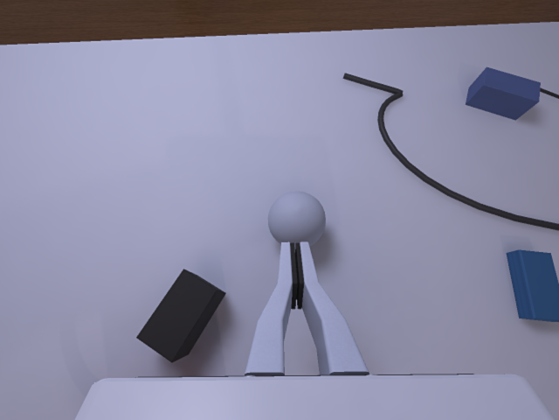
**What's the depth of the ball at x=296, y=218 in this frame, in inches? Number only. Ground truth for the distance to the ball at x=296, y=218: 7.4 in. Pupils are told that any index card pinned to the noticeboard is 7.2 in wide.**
7.4

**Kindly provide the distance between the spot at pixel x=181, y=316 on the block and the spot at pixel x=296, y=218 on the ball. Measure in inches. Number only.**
3.9

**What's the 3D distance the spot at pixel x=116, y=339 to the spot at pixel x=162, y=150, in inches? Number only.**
6.4

